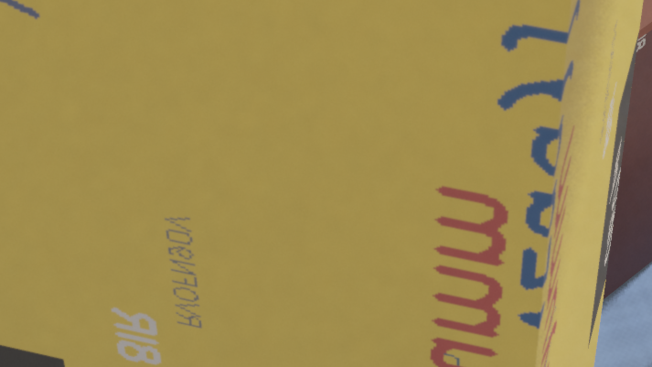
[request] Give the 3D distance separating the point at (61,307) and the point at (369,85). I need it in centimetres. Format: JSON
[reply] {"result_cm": 6}
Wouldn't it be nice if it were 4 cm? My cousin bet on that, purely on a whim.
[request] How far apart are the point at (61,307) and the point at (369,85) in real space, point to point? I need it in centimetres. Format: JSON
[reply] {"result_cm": 6}
